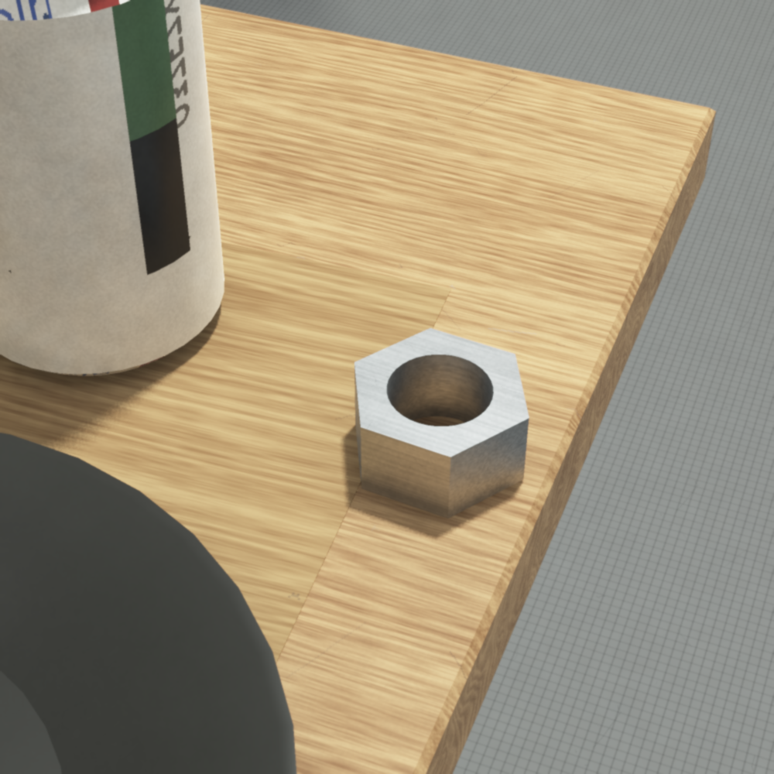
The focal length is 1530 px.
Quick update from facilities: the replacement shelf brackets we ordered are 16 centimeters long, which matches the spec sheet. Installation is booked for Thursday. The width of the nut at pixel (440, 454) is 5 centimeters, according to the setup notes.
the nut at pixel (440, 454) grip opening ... 5 centimeters
